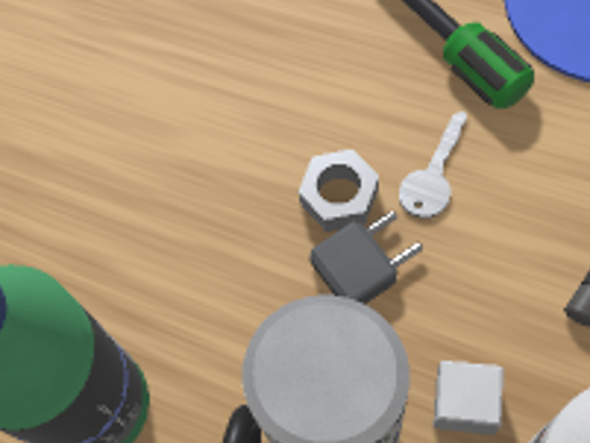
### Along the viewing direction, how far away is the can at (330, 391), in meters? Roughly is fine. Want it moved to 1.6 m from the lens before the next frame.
0.31 m

